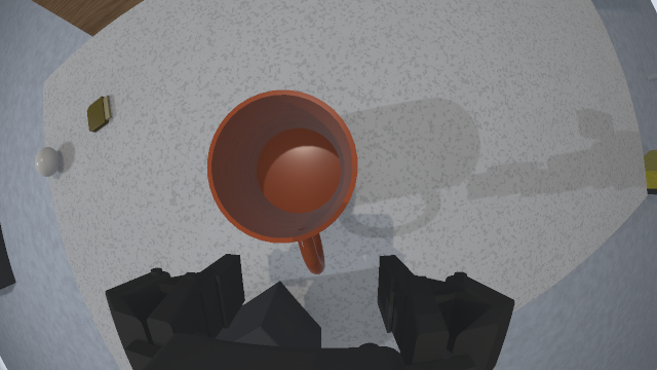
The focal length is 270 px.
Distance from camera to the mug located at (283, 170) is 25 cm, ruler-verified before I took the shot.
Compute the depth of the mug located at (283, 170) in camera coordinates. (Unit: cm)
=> 25
